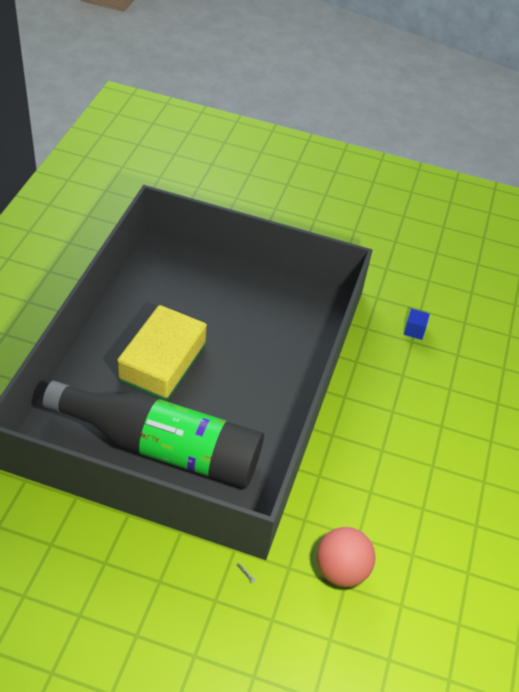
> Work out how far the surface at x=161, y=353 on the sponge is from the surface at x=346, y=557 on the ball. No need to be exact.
31 cm
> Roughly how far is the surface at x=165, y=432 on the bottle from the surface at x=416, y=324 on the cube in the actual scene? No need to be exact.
35 cm
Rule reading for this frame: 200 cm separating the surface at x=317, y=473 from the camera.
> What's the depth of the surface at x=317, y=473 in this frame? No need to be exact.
200 cm
